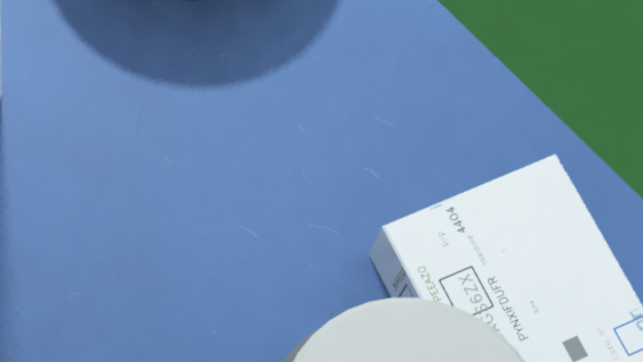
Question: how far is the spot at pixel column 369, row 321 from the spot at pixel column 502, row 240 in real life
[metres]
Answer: 0.148 meters

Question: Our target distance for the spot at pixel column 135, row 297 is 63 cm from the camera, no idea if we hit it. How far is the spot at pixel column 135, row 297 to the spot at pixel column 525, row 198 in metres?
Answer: 0.14 meters

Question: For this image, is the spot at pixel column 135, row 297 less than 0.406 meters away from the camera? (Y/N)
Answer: N

